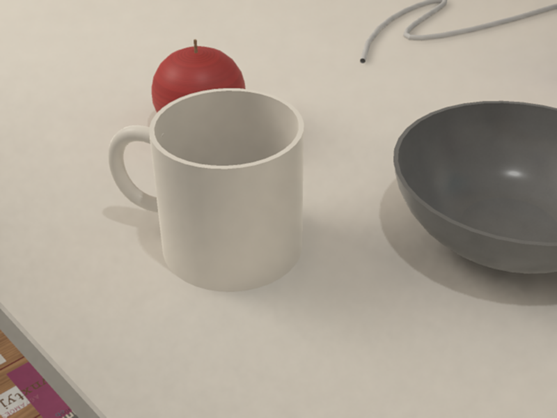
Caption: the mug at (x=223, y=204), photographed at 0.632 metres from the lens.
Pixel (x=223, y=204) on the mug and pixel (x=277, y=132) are 0.11 metres apart.
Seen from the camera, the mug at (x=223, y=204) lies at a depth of 0.632 metres.
